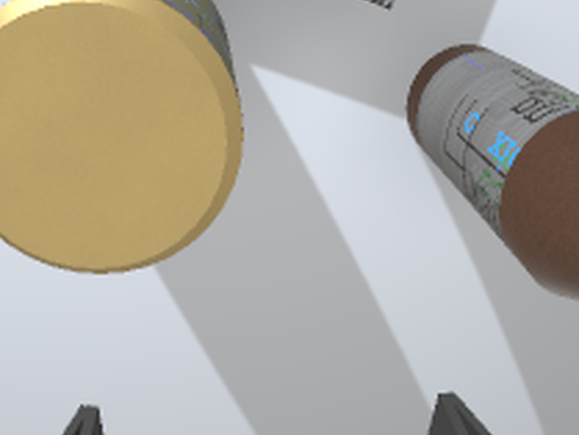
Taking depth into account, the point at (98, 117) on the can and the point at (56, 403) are 0.227 meters apart.
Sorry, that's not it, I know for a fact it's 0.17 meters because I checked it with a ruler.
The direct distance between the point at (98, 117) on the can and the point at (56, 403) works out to 0.17 meters.
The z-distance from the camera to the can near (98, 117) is 0.101 meters.
